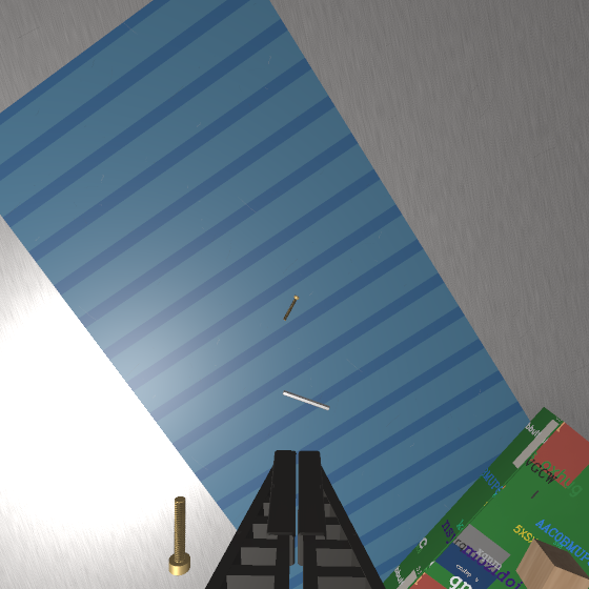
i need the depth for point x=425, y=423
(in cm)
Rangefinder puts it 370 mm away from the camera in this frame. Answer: According to the information above, 37 centimeters.
